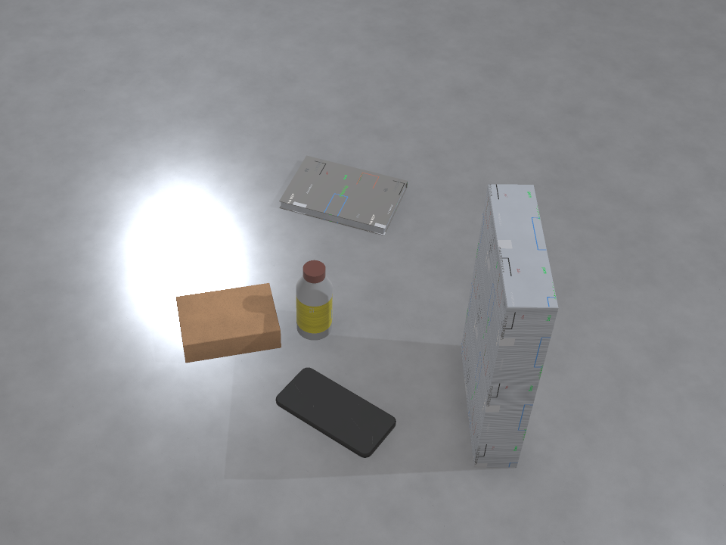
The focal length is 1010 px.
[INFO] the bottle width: 4.7 centimetres
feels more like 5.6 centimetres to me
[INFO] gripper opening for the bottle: 4.7 centimetres
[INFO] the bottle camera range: 133.8 centimetres
